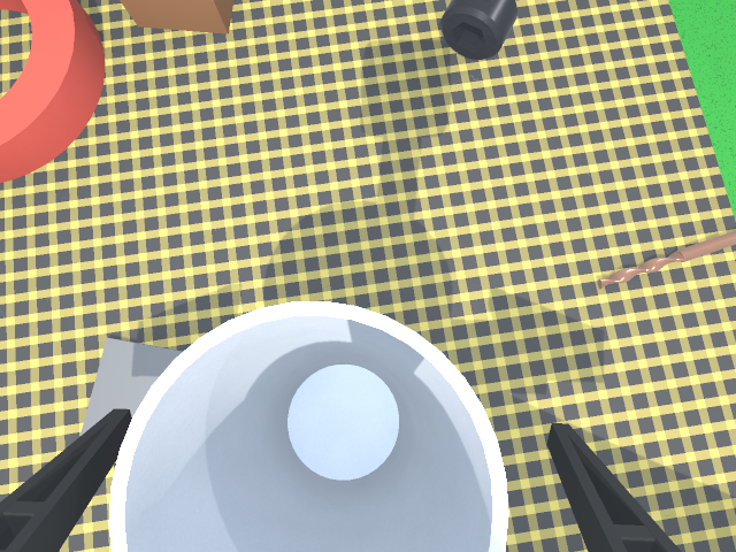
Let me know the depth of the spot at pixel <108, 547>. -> 7.6 inches
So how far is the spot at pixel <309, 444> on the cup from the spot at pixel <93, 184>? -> 6.2 inches
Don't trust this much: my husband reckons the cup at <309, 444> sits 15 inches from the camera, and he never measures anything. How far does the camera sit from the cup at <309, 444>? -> 7.7 inches
